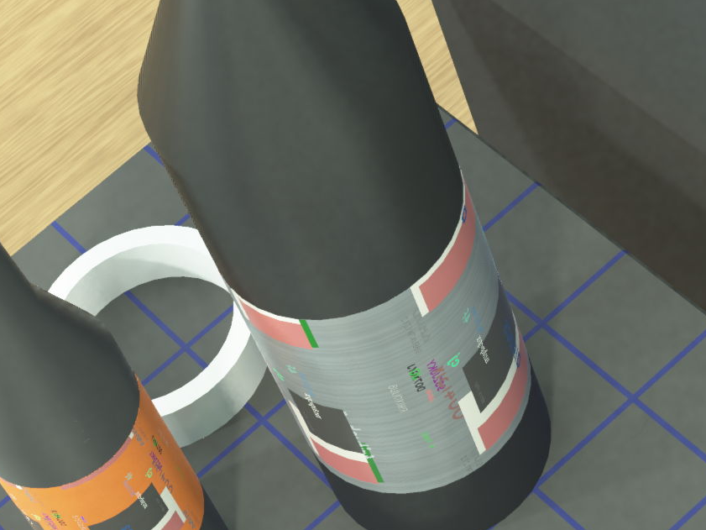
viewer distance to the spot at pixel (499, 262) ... 1.02 m
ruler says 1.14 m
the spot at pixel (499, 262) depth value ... 1.14 m
